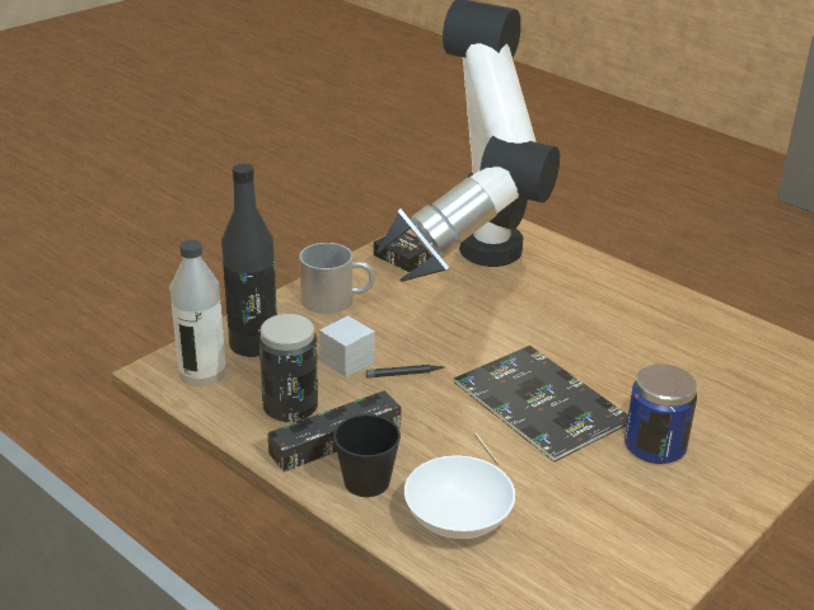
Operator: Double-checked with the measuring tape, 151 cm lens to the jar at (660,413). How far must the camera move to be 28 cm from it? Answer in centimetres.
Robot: 123
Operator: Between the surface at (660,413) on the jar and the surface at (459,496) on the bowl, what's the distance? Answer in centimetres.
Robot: 29
